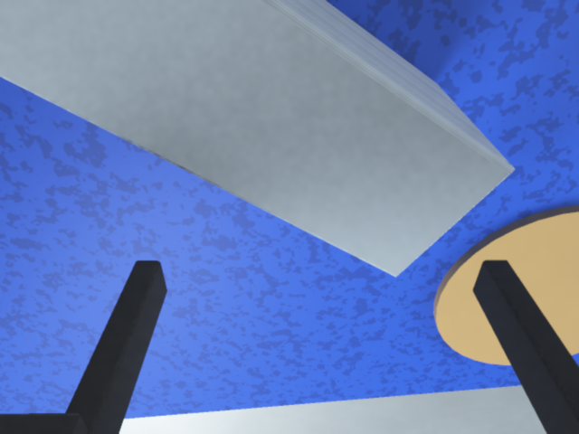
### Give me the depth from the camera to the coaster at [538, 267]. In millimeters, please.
About 169 millimetres

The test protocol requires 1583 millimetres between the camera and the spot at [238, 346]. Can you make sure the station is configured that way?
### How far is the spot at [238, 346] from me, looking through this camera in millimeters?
About 205 millimetres

